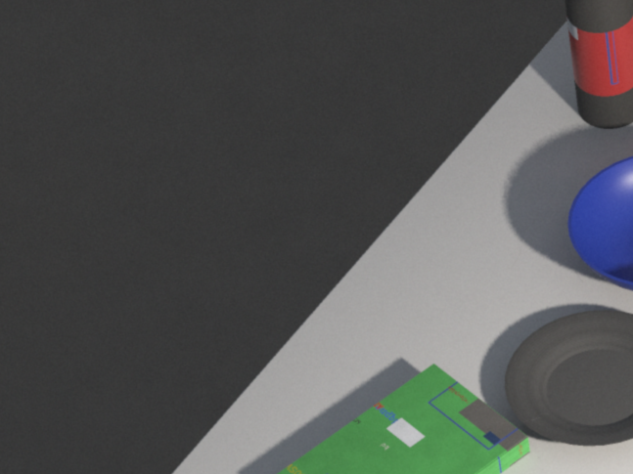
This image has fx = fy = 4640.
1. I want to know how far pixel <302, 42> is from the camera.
roughly 5.41 m
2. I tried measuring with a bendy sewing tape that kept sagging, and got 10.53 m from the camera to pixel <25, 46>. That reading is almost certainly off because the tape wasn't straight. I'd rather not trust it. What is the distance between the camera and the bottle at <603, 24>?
roughly 3.98 m
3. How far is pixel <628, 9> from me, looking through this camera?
roughly 3.98 m
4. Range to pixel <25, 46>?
roughly 5.47 m
